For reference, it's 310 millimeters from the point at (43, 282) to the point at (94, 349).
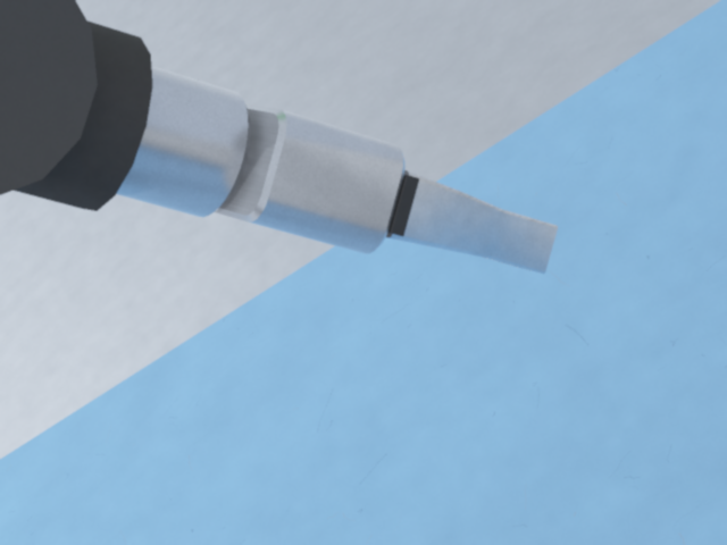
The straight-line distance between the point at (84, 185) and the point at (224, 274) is 1871 millimeters.
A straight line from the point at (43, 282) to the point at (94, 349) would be 310 millimeters long.
